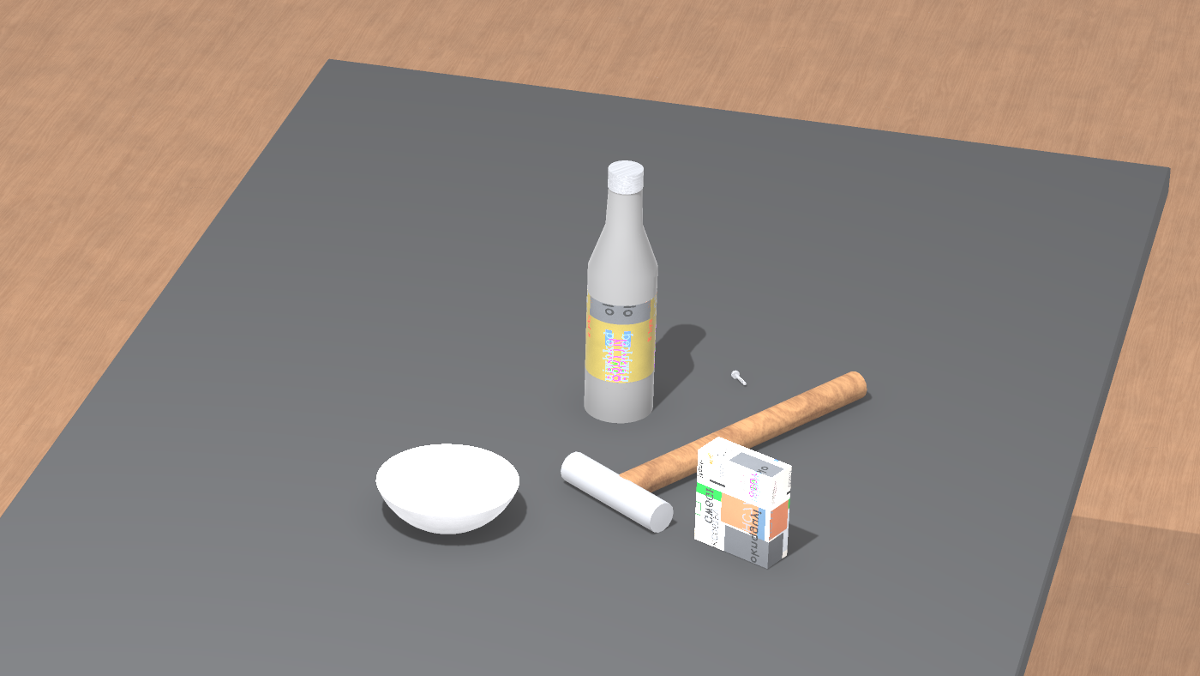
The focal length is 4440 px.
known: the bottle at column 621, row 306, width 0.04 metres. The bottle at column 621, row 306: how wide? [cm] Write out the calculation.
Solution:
Real span = 4.0 cm (given)
No estimate is needed, so the answer is 4.0 cm.
